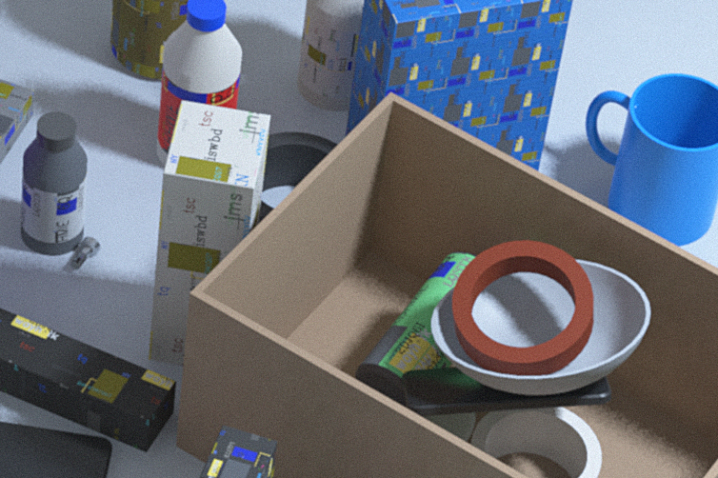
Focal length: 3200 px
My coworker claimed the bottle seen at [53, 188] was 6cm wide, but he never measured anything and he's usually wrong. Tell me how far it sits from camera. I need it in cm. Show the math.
Real size ≈ 4.8 cm
Edges: (22, 182), (86, 185)
Size in the image = √((86 - 22)² + (185 - 182)²) = 64 px
Depth = focal length · real size / size in the image = 3200 · 4.8 / 64 = 240.0 cm
